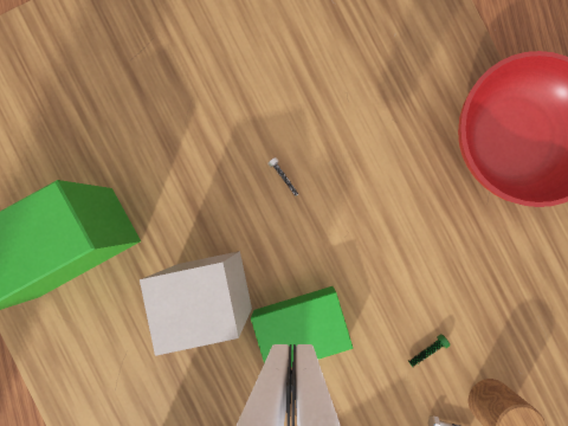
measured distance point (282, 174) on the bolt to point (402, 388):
17 centimetres
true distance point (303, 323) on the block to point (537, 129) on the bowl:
21 centimetres
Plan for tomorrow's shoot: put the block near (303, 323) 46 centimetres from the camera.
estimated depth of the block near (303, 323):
22 centimetres
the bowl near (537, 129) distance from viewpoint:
23 centimetres
